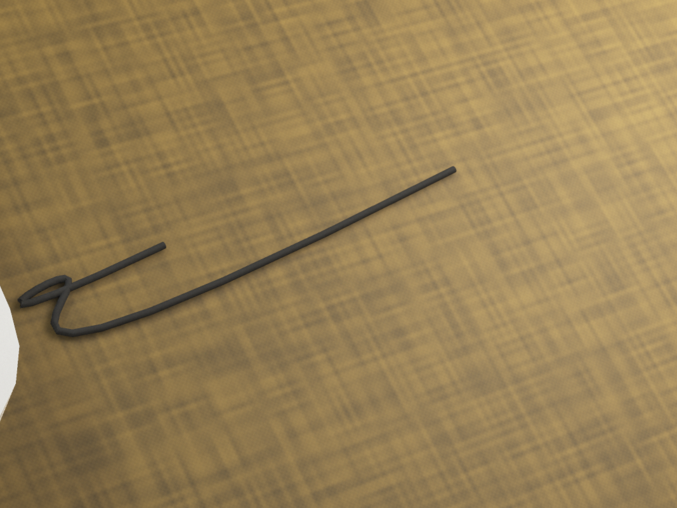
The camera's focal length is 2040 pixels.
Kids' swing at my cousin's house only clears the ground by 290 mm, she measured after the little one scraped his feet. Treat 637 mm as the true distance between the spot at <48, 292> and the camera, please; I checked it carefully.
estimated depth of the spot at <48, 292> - 637 mm
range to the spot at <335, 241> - 683 mm
